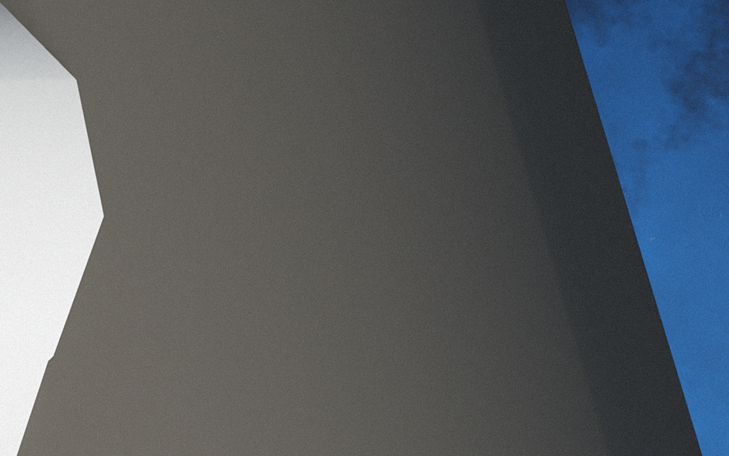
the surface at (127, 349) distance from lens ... 7.5in
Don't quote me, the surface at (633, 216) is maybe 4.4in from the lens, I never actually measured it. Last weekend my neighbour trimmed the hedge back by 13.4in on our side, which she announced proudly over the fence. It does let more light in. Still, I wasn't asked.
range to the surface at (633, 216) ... 24.7in
